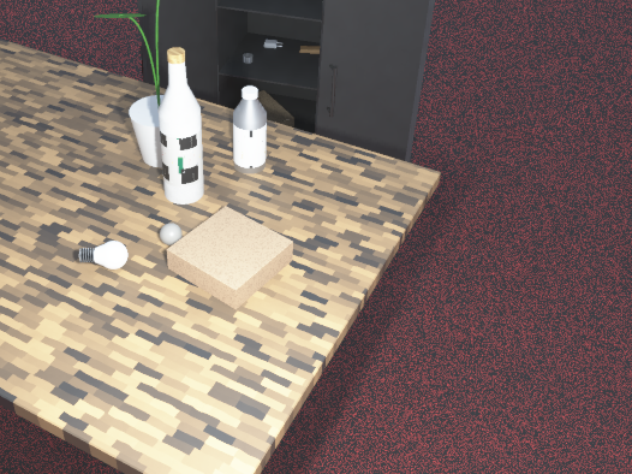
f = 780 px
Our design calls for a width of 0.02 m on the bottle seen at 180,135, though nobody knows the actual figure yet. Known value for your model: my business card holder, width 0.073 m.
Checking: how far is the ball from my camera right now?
1.36 m from the camera.

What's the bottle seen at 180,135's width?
I'd put it at 0.07 m.

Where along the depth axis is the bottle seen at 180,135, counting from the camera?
1.38 m from the camera.

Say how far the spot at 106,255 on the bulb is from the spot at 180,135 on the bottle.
~0.25 m

